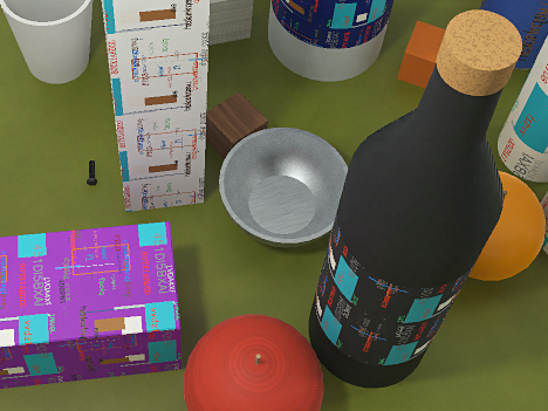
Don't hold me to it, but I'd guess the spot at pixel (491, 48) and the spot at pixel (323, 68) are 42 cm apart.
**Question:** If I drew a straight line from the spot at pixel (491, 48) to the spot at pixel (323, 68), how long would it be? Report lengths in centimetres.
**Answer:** 34.9 cm.

